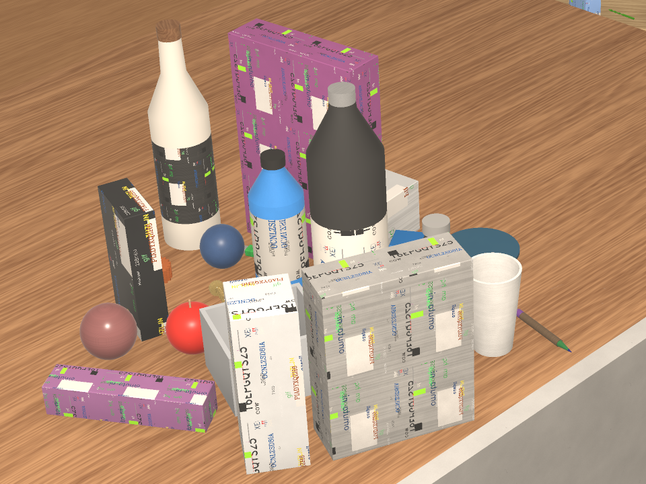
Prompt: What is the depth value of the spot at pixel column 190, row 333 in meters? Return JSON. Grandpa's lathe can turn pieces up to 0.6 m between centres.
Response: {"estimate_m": 1.8}

